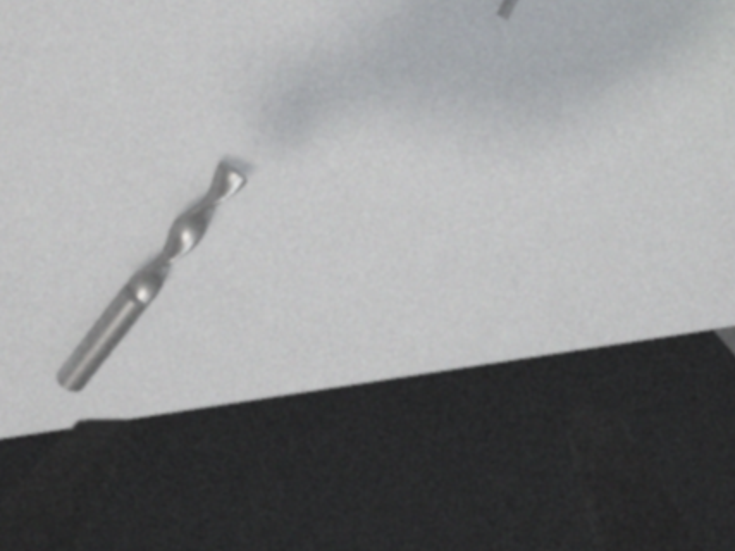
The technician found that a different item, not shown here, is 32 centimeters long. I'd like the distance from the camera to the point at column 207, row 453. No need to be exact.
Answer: 47 centimeters
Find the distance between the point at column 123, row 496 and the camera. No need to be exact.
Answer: 45 centimeters
